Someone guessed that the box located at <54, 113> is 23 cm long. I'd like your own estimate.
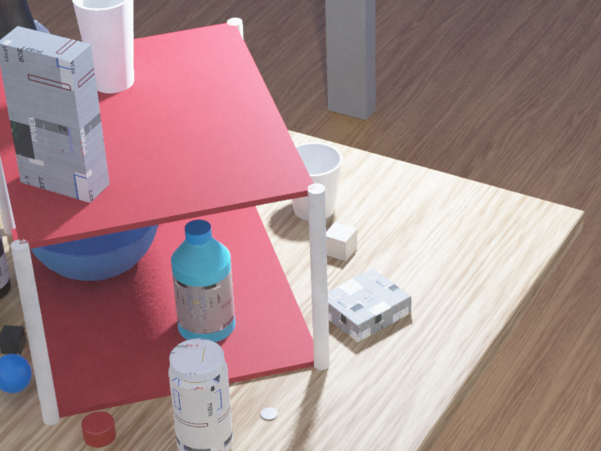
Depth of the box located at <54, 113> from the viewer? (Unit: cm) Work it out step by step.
Real span ~ 17.6 cm
Edges: (42, 32), (63, 194)
Span in the image = sqrt((63 - 42)**2 + (194 - 32)**2) = 163 px
Focal length ~ 1570 px
Depth = focal length * real span / span in the image = 1570 * 17.6 / 163 = 169.5 cm
